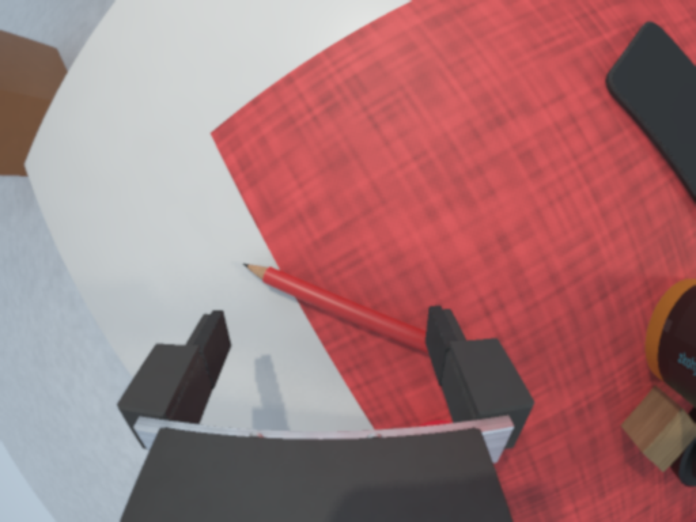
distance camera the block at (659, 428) roughly 12.5 centimetres
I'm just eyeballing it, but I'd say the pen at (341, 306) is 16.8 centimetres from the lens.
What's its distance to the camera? roughly 18.3 centimetres
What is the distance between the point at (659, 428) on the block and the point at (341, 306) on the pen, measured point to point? roughly 20.7 centimetres
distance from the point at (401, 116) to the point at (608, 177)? roughly 12.2 centimetres
